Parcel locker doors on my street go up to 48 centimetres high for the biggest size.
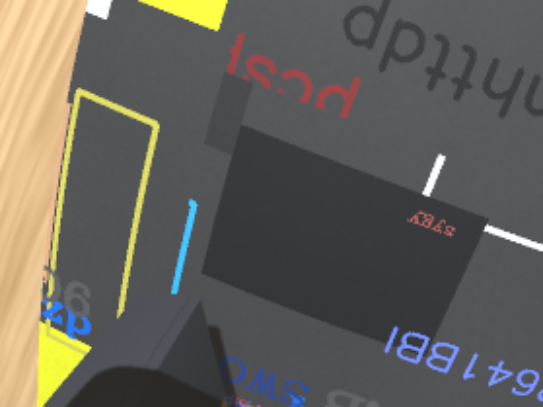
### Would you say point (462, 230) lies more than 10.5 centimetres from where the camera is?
No.

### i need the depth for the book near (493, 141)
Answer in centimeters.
8.5 centimetres.

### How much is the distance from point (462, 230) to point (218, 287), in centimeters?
3.9 centimetres.

